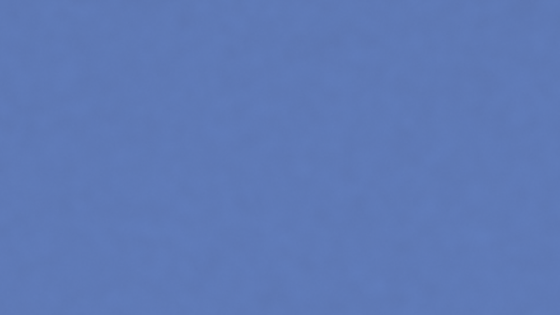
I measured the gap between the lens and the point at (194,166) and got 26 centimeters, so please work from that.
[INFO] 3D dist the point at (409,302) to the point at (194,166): 4.4 centimeters
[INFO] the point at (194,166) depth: 26 centimeters
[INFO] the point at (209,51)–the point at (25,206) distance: 5 centimeters
